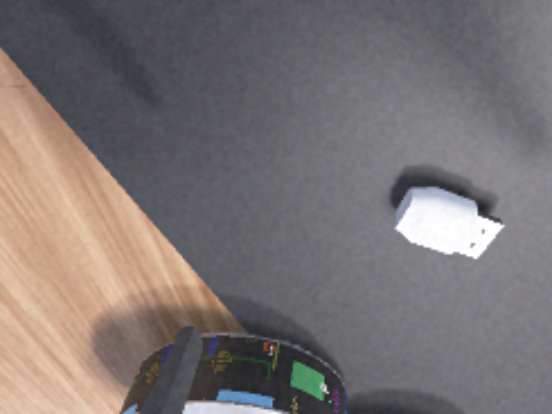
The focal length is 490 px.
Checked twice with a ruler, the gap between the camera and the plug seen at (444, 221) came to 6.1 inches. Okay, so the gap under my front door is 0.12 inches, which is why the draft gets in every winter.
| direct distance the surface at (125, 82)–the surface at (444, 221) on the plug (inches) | 4.2 |
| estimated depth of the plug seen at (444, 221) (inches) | 6.1 |
